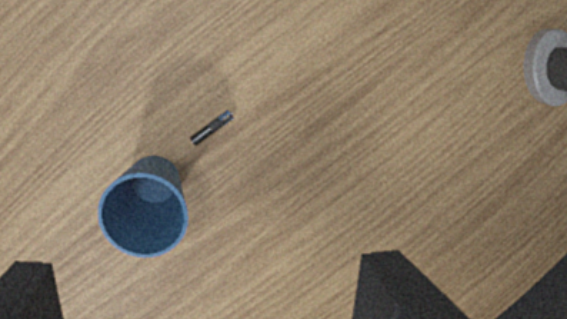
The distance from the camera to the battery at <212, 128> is 15in.
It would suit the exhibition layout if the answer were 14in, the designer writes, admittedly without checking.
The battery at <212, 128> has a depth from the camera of 15in.
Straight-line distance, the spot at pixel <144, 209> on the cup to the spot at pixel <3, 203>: 6.2in.
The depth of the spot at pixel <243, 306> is 17.7in.
